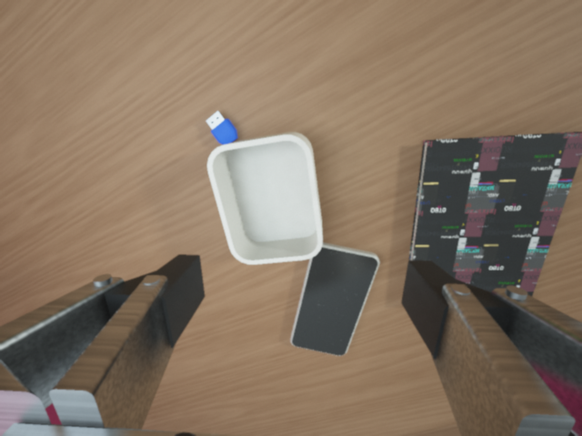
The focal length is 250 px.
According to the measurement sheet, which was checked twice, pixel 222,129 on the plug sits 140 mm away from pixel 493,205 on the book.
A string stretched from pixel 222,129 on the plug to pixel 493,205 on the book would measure 140 mm.
